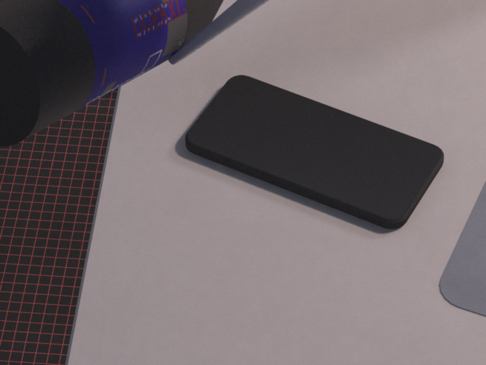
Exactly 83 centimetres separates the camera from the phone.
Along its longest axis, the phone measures 11.2 centimetres.
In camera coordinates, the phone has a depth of 83 centimetres.
